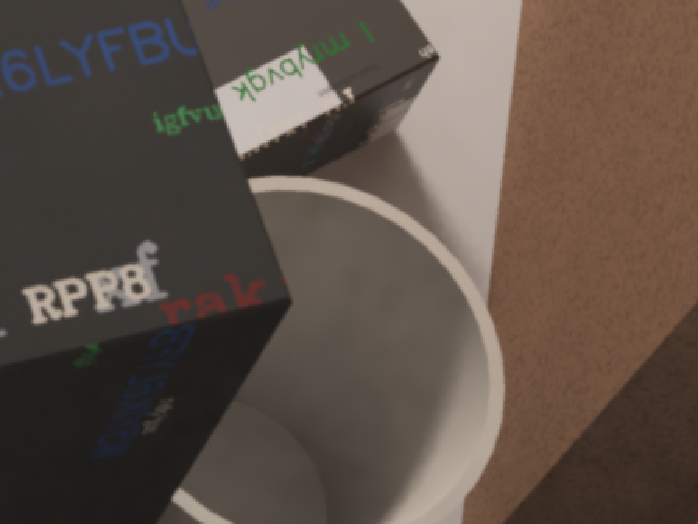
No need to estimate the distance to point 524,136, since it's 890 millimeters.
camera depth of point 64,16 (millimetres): 642
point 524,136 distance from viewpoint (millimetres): 890
